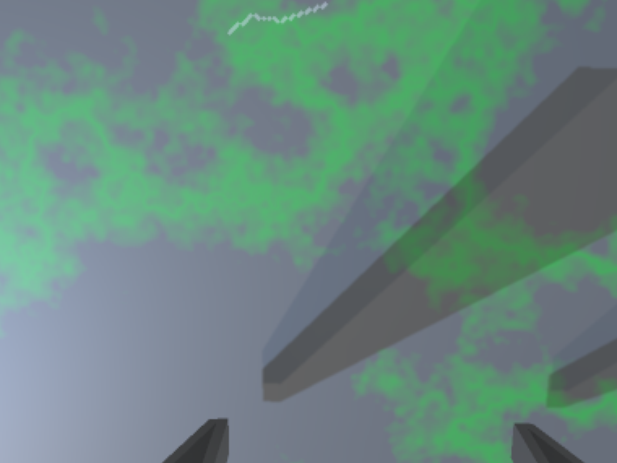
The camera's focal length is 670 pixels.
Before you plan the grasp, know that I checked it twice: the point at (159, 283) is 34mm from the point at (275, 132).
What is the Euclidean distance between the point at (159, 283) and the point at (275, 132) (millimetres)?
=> It's 34mm.
